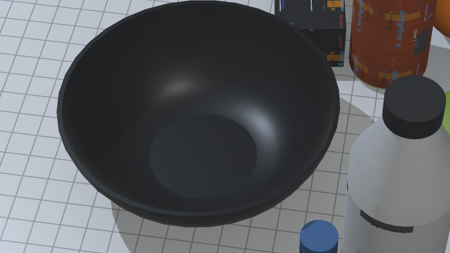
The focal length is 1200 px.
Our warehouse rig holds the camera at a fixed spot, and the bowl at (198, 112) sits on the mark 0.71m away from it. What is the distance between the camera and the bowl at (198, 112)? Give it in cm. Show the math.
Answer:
Depth = 71.0 cm (your figure)
Answer: 71.0 cm
